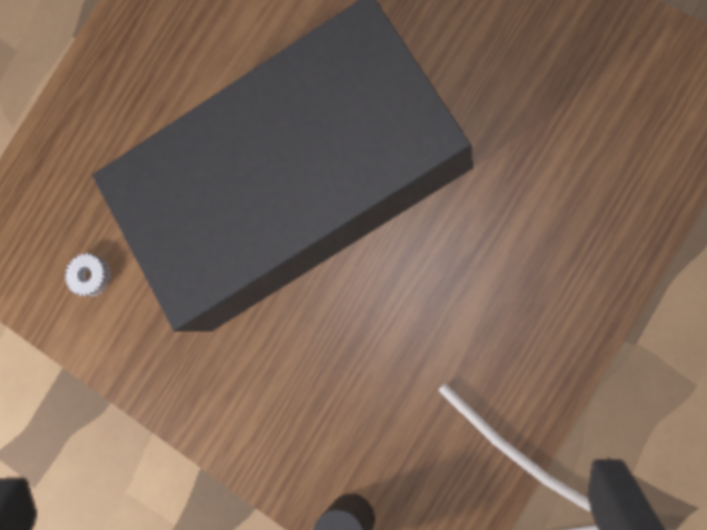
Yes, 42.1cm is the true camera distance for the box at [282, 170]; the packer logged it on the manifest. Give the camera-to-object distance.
42.1cm

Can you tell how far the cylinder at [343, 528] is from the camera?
around 41.8cm

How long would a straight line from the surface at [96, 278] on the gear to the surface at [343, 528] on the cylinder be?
around 23.9cm

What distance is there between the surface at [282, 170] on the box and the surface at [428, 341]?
around 14.6cm

